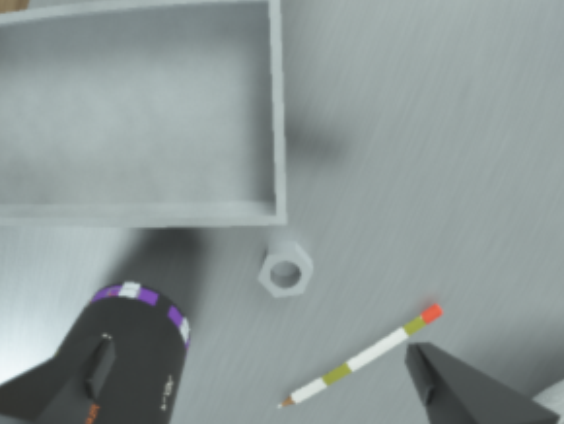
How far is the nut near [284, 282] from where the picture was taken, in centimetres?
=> 26.5cm
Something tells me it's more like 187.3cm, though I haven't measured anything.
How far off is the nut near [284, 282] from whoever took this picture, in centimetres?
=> 26.5cm
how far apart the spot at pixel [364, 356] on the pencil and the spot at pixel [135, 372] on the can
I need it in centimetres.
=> 14cm
